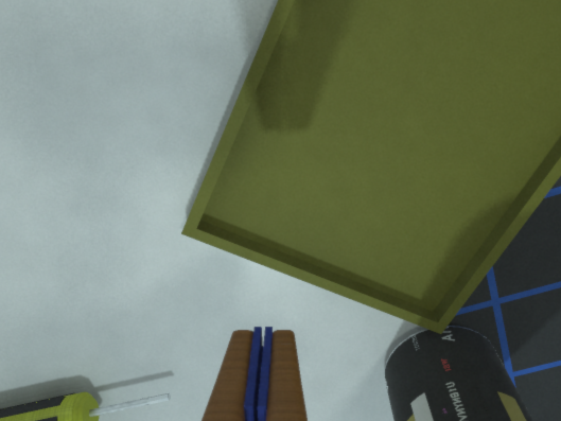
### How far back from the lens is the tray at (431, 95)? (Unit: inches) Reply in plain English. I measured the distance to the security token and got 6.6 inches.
Approximately 6.6 inches.

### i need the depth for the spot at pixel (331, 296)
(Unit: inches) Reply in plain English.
Roughly 8.3 inches from the viewpoint.

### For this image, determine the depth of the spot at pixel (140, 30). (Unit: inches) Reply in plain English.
Depth: 6.5 inches.

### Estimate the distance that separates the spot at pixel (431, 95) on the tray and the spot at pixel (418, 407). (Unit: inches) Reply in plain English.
roughly 4.7 inches

